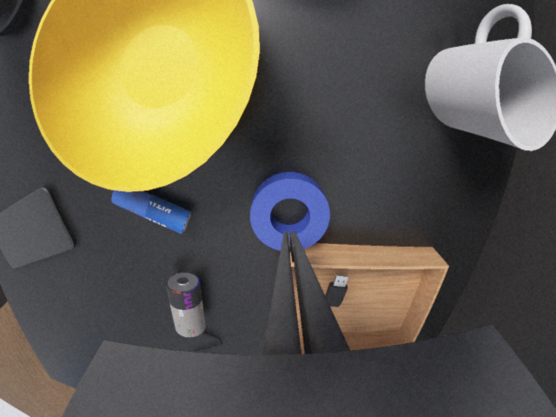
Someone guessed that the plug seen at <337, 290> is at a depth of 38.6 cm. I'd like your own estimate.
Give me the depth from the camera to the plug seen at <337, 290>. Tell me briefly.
Close to 26.2 cm.
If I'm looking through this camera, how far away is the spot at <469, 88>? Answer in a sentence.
It's 14.4 cm away.
